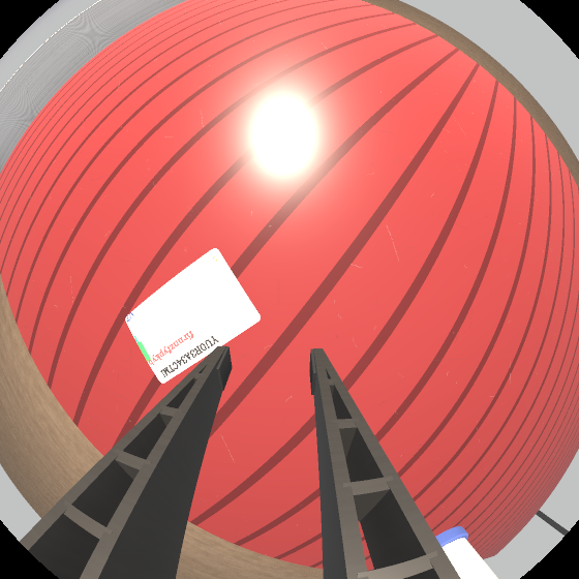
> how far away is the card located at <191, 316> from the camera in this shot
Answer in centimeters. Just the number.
13.5
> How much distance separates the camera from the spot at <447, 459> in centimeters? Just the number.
13.2
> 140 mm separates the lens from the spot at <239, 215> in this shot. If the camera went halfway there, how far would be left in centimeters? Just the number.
7
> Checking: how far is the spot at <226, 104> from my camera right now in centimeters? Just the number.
14.6
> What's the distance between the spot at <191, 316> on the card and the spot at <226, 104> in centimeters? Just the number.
17.4
